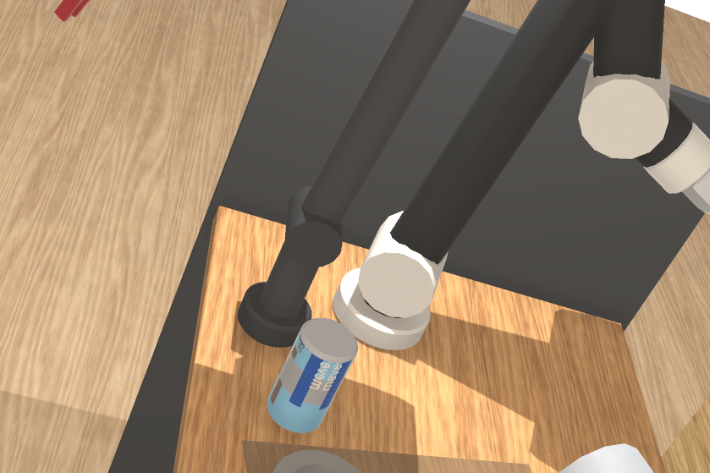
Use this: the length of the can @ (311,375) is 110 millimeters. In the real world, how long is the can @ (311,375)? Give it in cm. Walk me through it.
Physical size ≈ 11.0 cm (from the question)
There's nothing to calculate: the length is 11.0 cm.
